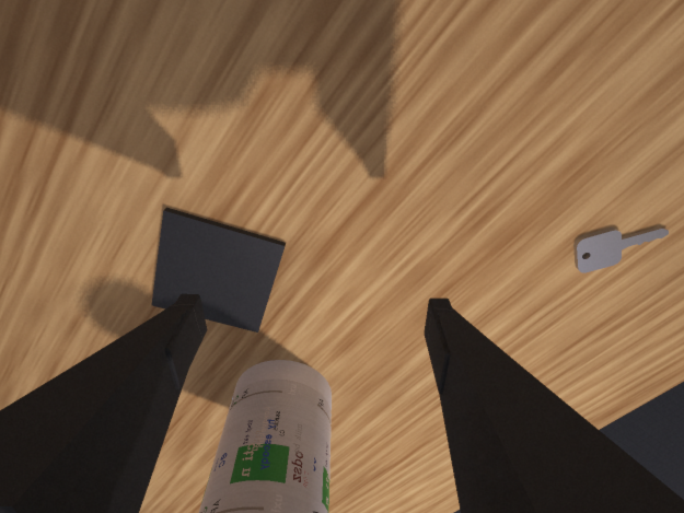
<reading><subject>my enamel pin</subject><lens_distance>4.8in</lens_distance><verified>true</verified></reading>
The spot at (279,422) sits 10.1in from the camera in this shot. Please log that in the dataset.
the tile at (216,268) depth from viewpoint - 10.1in
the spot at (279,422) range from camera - 10.1in
